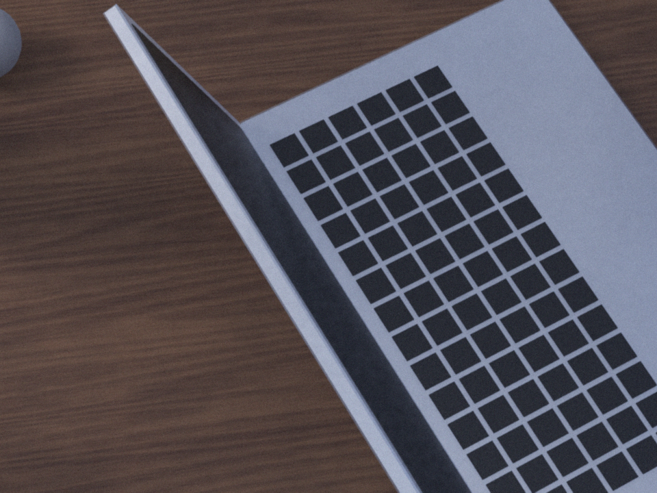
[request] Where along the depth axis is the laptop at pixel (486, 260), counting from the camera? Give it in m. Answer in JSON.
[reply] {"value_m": 1.095}
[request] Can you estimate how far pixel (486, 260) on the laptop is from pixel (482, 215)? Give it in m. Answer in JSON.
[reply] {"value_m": 0.028}
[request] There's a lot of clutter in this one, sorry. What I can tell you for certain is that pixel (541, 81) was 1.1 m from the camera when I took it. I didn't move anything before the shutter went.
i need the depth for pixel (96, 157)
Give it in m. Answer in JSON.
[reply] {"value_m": 1.072}
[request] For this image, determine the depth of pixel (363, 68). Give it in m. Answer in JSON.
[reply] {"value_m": 1.095}
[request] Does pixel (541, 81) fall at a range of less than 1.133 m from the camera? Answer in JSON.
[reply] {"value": true}
